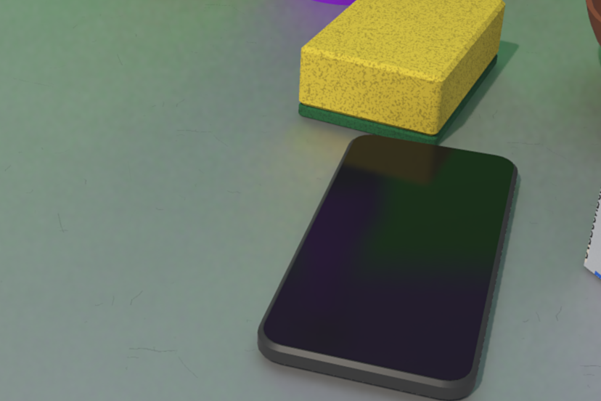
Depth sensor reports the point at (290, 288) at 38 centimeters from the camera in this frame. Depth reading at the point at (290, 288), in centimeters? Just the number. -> 38
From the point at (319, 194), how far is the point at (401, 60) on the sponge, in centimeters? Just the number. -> 7.8
